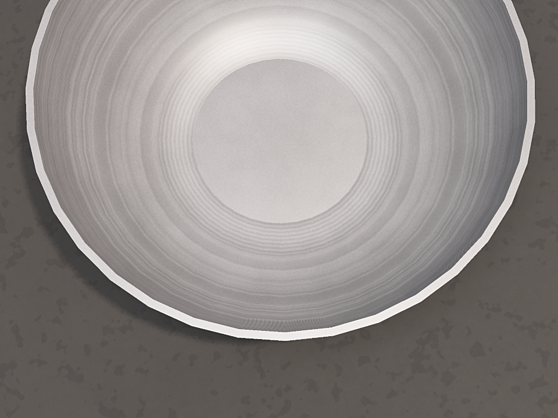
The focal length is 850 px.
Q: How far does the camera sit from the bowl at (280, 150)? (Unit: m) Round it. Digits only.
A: 0.39
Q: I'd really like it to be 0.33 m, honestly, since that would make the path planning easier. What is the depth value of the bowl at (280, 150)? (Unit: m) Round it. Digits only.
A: 0.39
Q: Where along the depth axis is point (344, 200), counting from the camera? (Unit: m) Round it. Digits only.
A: 0.39
